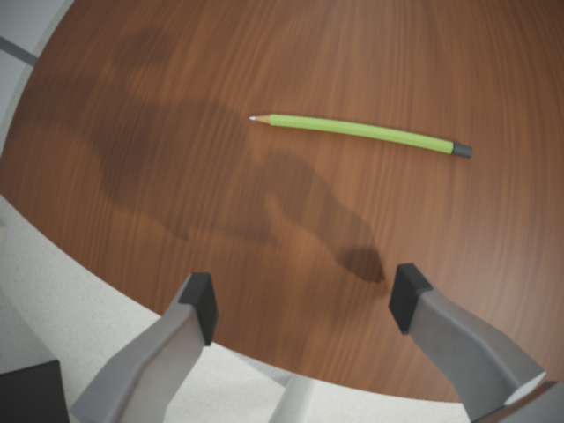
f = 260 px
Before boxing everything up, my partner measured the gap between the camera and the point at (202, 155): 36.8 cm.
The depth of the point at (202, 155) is 36.8 cm.
